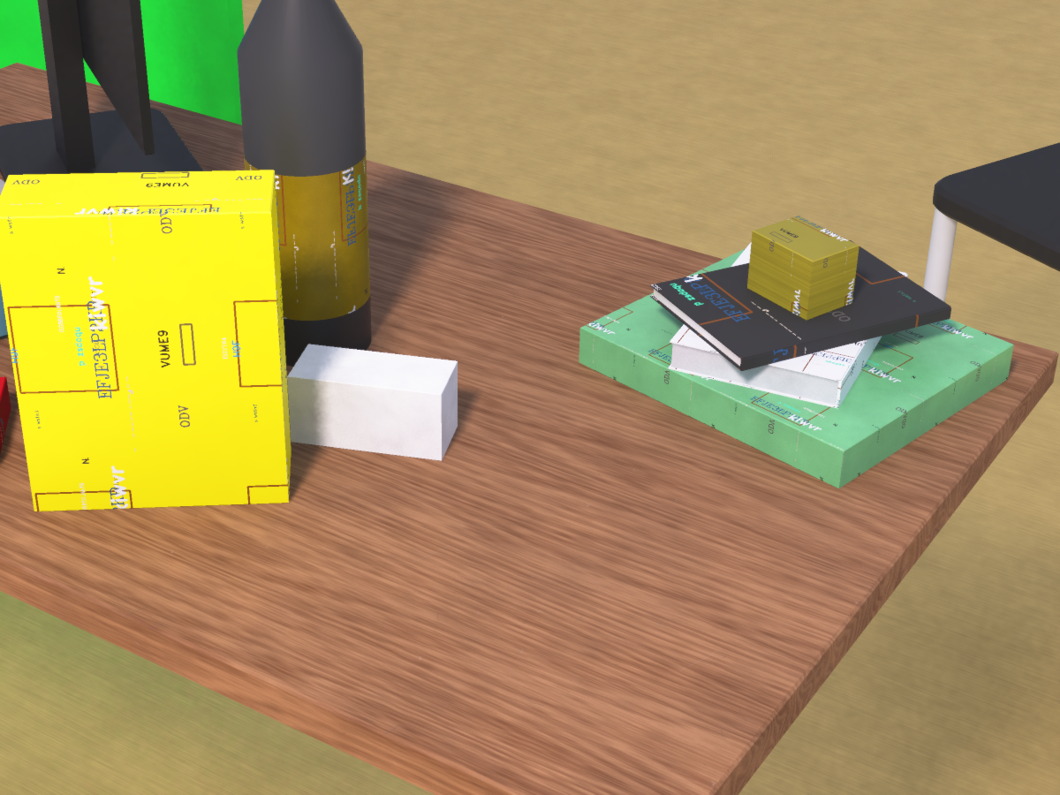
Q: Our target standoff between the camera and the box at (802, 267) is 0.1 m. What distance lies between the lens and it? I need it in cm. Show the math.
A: Real span ≈ 8.2 cm
Endpoints: (751, 242), (853, 293)
Apparent span = √((853 - 751)² + (293 - 242)²) = 114 px
Focal length ≈ 1780 px
Depth = focal length · real span / apparent span = 1780 · 8.2 / 114 = 128.0 cm
